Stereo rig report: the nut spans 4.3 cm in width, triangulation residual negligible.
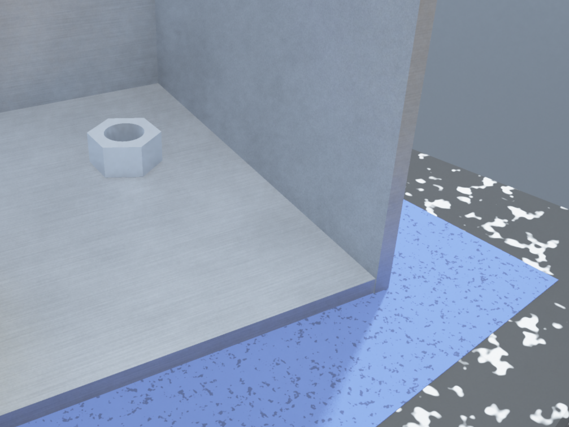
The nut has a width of 4.3 cm.
